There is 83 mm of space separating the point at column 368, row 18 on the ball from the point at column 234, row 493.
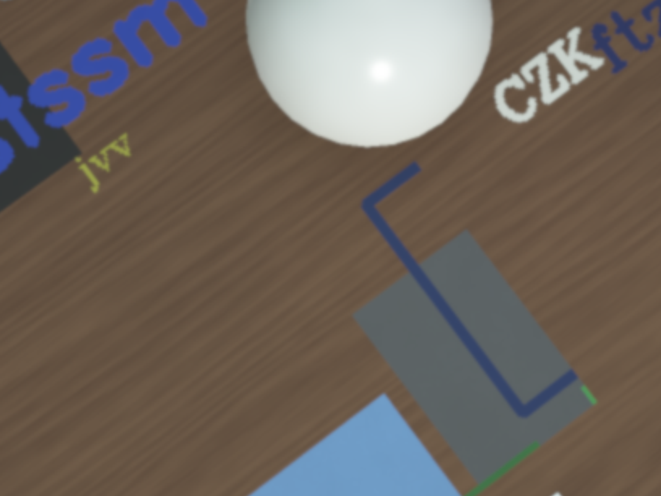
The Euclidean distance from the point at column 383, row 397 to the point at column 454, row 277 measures 24 mm.
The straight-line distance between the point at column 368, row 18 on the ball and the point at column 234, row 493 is 83 mm.
